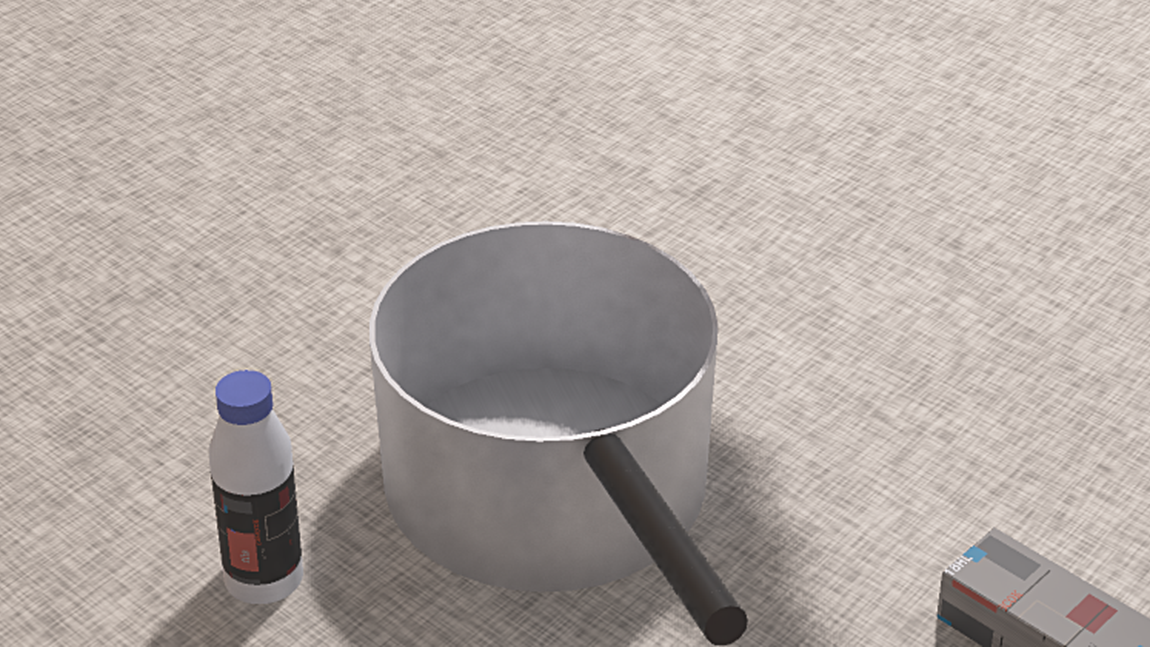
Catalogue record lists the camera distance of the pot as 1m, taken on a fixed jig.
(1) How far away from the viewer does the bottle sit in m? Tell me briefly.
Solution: Depth: 0.85m.
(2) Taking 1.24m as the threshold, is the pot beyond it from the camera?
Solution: No.
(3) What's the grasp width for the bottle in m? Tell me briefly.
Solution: 0.033m
